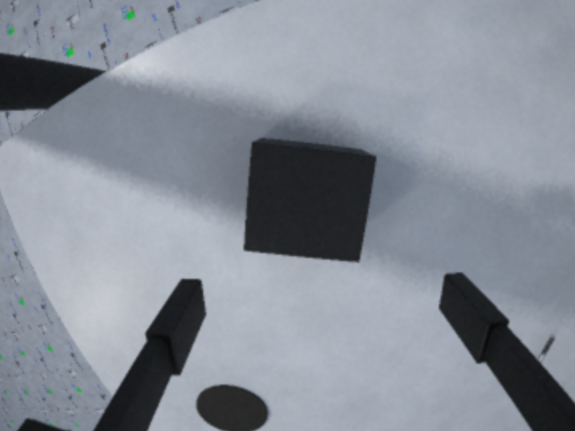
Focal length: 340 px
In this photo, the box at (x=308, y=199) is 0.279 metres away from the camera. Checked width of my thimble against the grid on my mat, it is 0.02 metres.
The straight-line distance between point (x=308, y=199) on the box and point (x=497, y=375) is 0.206 metres.
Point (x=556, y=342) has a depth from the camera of 0.404 metres.
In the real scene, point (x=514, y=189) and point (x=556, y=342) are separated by 0.294 metres, point to point.
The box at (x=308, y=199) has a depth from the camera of 0.279 metres.
